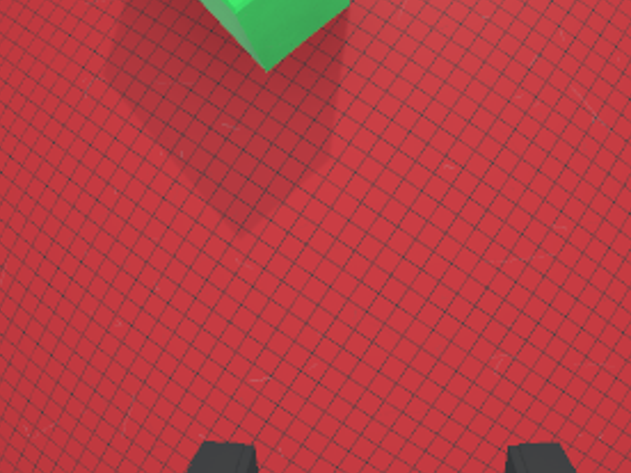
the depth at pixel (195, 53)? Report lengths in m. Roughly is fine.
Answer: 0.23 m
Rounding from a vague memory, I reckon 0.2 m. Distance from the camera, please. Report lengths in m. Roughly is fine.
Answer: 0.23 m
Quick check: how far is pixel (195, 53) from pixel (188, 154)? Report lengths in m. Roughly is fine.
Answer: 0.04 m
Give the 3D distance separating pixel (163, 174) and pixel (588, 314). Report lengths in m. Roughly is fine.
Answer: 0.17 m
